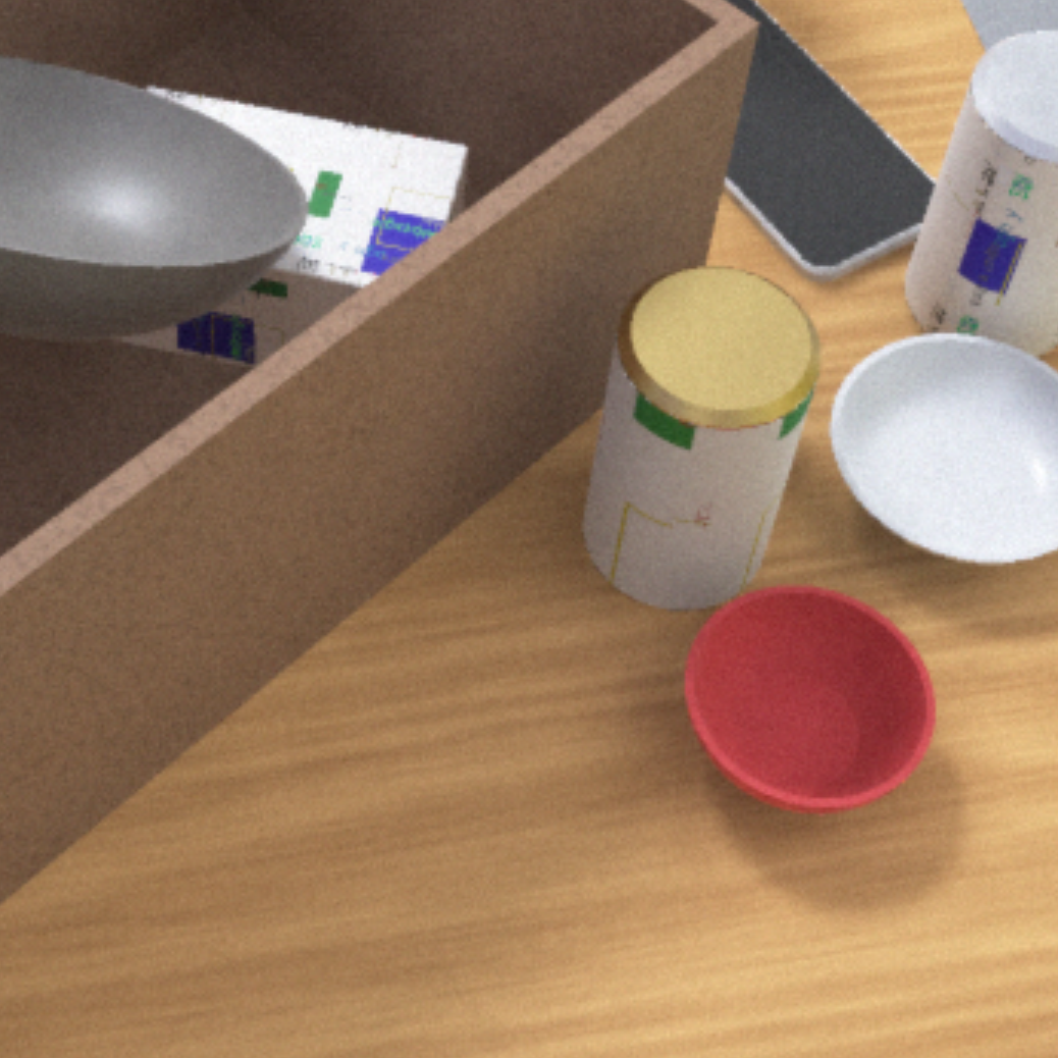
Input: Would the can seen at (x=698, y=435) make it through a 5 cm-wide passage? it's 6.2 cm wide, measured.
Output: no
